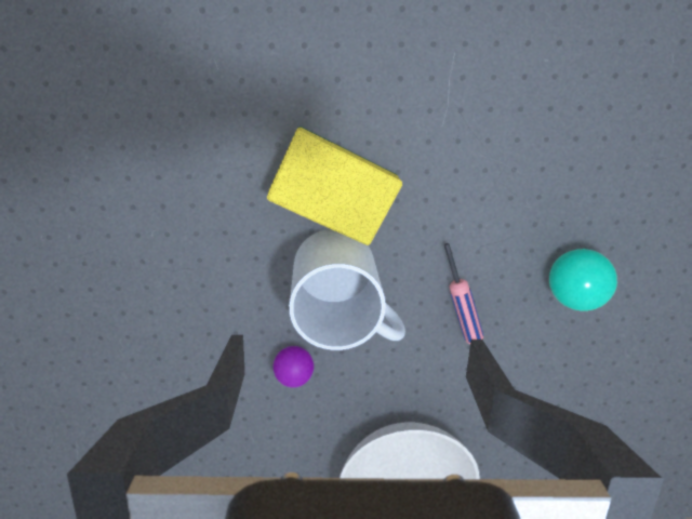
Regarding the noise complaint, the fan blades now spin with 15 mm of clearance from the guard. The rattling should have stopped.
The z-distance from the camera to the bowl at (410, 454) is 571 mm.
